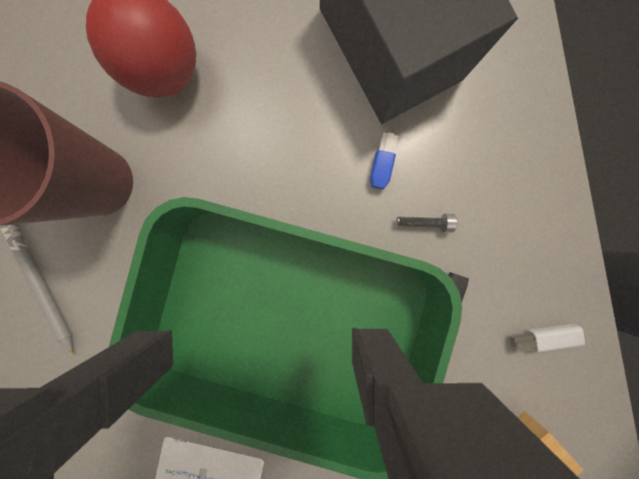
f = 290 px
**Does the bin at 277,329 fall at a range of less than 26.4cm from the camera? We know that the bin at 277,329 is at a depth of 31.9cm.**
no

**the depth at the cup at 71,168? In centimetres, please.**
23cm

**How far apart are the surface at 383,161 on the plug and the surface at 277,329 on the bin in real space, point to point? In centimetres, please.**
21.1cm

